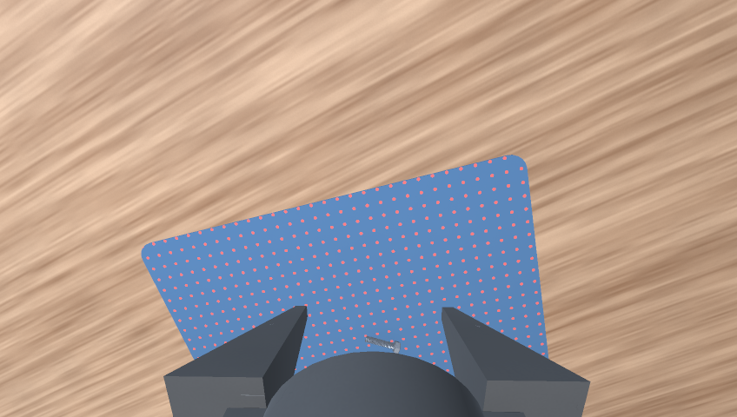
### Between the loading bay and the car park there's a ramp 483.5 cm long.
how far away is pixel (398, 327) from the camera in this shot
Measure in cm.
23.5 cm

